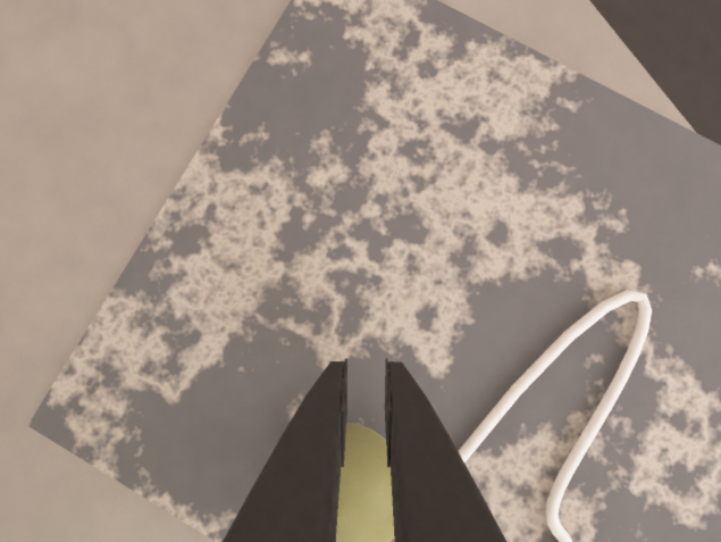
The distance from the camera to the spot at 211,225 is 313 mm.
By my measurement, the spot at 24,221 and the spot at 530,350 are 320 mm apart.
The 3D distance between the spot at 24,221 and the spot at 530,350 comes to 320 mm.
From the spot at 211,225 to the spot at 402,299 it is 125 mm.
